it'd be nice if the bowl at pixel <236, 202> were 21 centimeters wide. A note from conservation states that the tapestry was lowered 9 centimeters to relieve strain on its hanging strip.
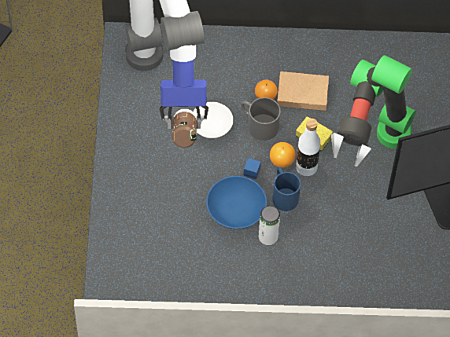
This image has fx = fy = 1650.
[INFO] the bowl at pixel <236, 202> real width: 15 centimeters.
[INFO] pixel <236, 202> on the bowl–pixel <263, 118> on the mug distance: 29 centimeters.
